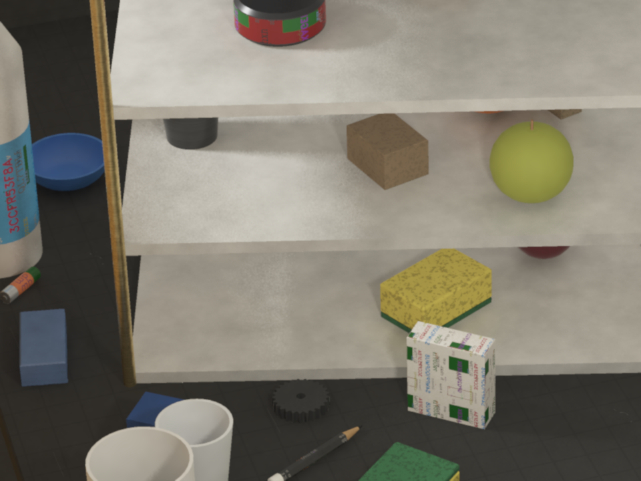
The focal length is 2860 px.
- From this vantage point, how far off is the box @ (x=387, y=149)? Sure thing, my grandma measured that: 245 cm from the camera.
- 245 cm
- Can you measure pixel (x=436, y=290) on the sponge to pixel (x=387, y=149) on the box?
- Approximately 14 cm
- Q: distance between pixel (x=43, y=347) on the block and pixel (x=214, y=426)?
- Approximately 23 cm
